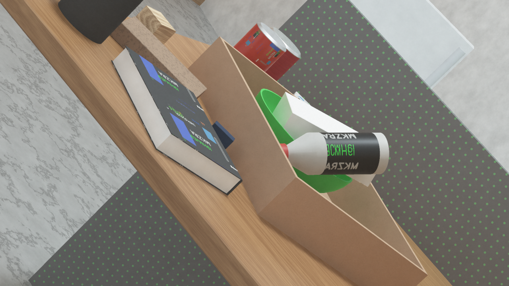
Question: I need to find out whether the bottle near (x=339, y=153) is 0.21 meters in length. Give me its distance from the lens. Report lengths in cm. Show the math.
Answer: Physical span ≈ 15.7 cm
Edge pixels: (285, 153), (389, 153)
Span in the image = 389 - 285 = 104 px
Focal length ≈ 1460 px
Distance = focal length * physical span / span in the image = 1460 * 15.7 / 104 = 220.4 cm
